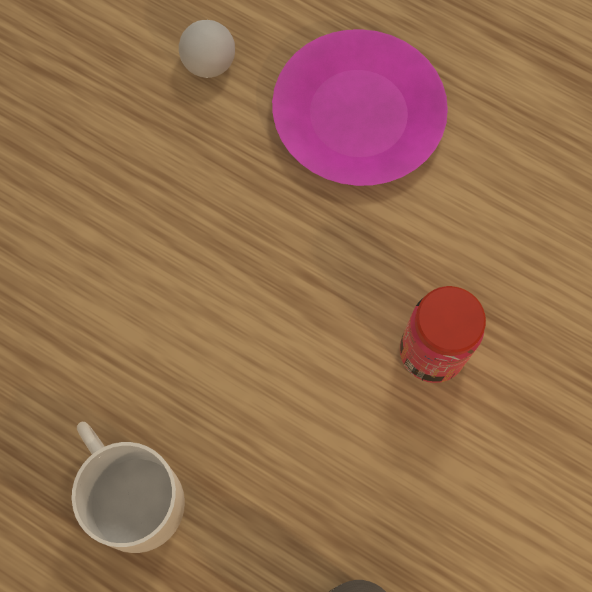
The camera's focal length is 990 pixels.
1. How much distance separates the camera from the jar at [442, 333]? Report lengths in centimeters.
about 81.8 cm
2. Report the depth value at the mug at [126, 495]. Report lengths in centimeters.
about 87.7 cm
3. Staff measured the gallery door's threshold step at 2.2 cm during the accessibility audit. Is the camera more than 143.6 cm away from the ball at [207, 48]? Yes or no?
no
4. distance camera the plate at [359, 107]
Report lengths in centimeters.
about 99.9 cm
